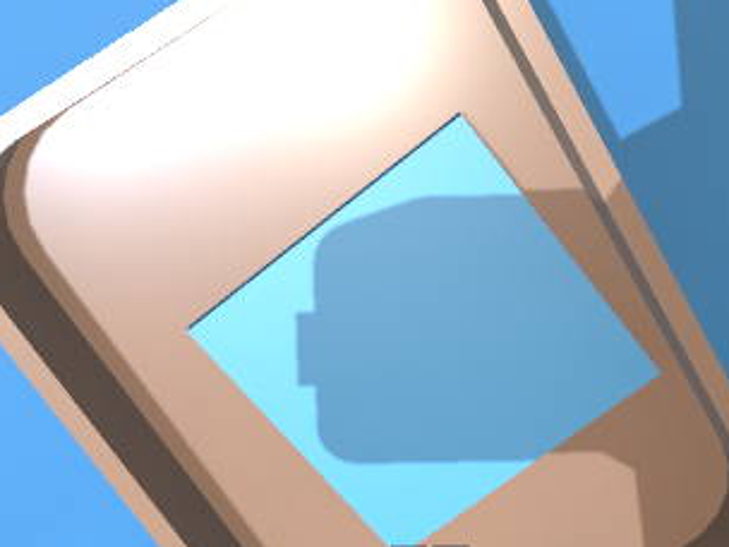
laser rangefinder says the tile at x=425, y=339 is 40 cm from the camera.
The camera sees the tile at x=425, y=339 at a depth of 40 cm.
